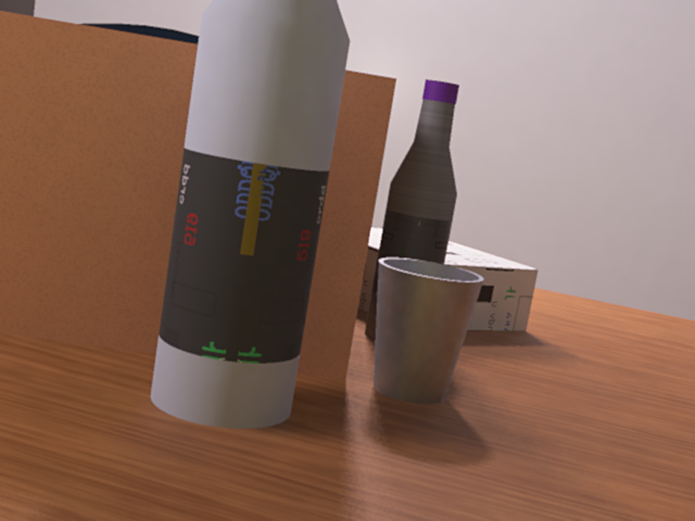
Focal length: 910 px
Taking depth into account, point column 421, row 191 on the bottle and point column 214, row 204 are 11.7 inches apart.
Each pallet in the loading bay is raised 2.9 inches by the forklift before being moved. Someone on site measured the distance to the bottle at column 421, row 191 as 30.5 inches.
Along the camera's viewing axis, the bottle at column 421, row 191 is 30.5 inches out.
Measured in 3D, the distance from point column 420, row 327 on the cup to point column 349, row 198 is 4.1 inches.
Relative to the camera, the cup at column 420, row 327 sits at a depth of 24.6 inches.
